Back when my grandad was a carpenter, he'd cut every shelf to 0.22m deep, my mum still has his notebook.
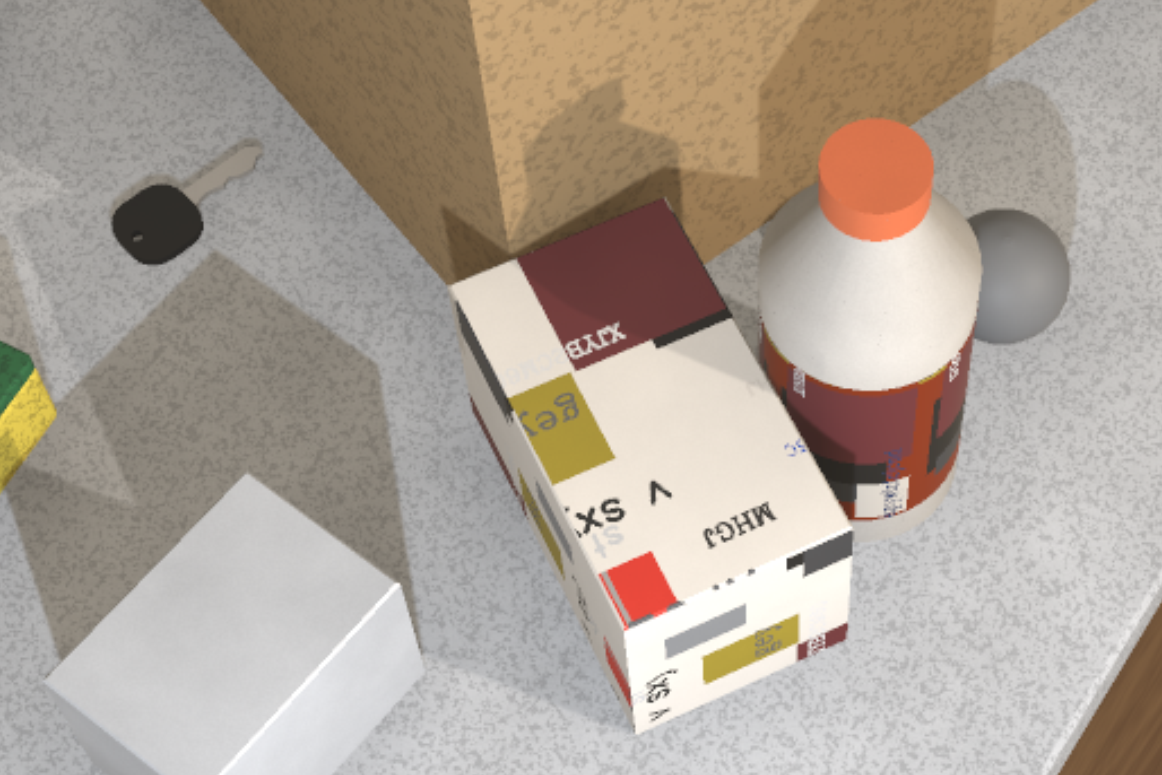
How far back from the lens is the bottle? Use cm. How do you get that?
True size ≈ 5.9 cm
Edges: (760, 329), (973, 329)
Size in the image = 973 − 760 = 213 px
Focal length ≈ 2660 px
Depth = focal length × true size ÷ size in the image = 2660 × 5.9 ÷ 213 = 73.7 cm
